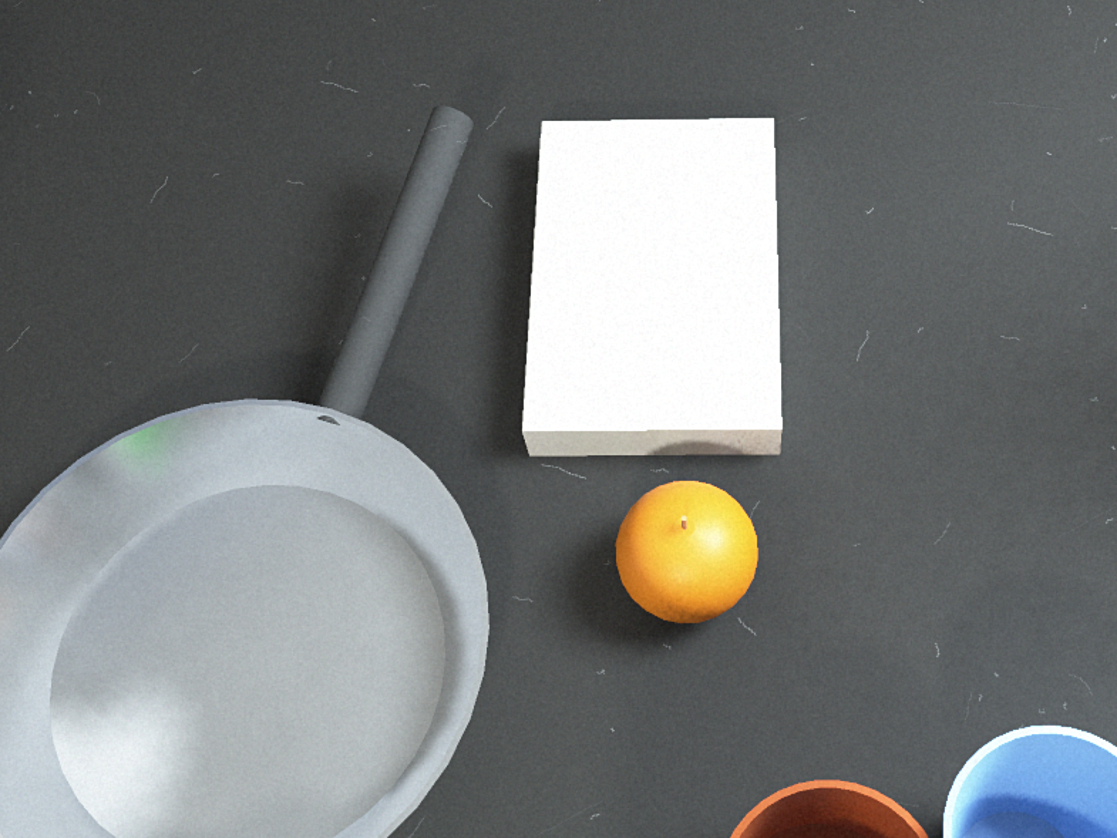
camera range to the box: 717 millimeters
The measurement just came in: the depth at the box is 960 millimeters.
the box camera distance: 960 millimeters
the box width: 167 millimeters
